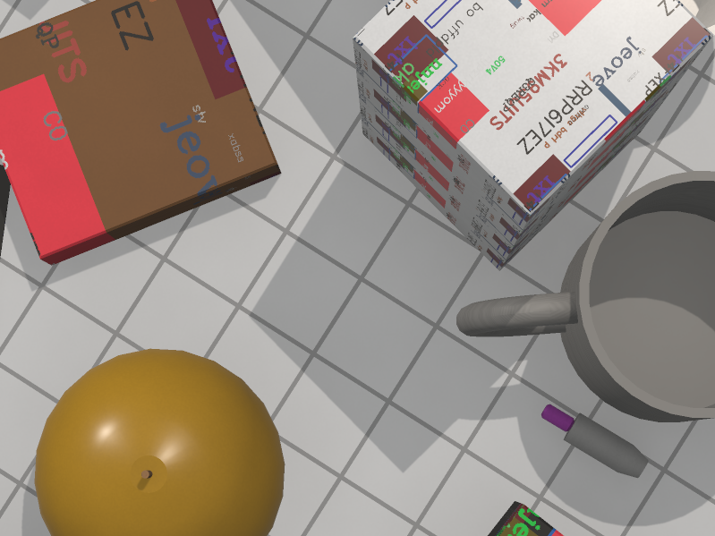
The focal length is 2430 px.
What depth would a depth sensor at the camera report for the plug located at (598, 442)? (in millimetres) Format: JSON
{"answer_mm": 825}
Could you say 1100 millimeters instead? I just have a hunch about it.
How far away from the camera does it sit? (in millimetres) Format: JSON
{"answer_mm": 825}
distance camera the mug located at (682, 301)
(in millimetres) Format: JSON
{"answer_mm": 835}
